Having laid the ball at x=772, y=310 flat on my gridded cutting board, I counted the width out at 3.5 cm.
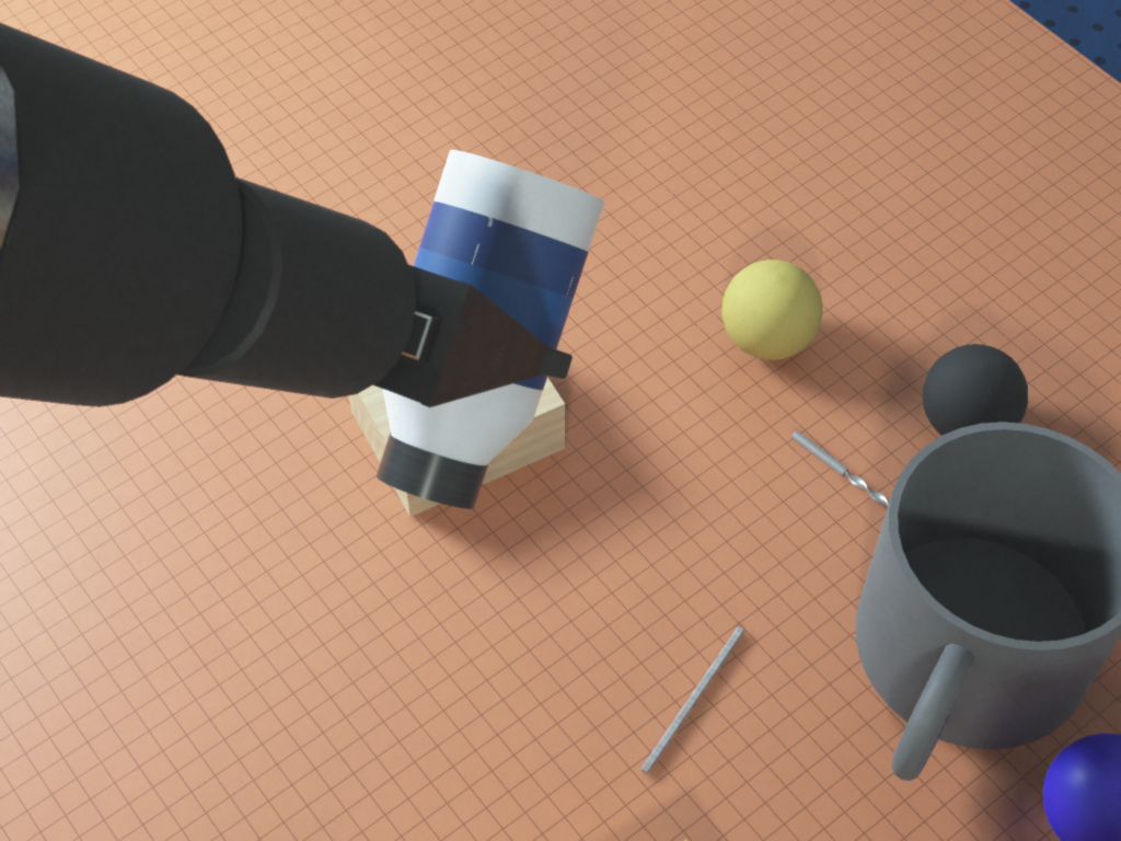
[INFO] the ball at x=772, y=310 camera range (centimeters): 59.8
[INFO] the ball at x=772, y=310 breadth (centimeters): 3.5
